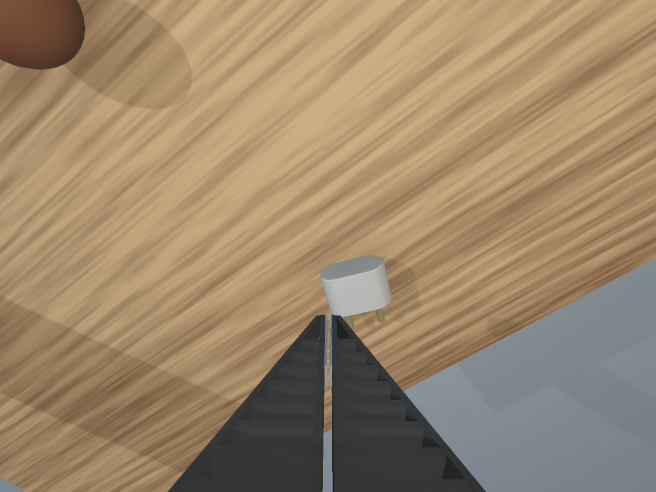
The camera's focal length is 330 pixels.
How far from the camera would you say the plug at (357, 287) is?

Relative to the camera, the plug at (357, 287) sits at a depth of 18cm.

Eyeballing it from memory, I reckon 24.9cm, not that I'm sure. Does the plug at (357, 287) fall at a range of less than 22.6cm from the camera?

Yes.

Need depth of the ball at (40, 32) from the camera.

The depth of the ball at (40, 32) is 12.6cm.

